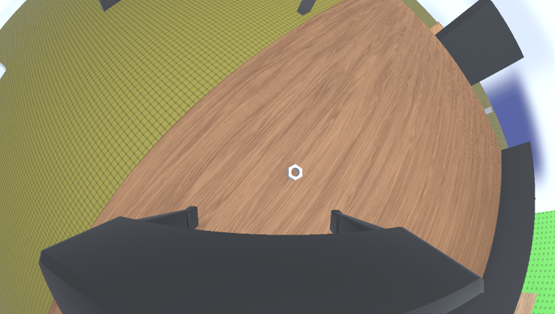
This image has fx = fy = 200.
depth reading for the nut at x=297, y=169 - 0.279 meters.
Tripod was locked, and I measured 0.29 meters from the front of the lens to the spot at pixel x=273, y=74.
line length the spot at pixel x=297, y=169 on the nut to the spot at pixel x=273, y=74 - 0.149 meters.
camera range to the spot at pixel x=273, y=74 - 0.29 meters.
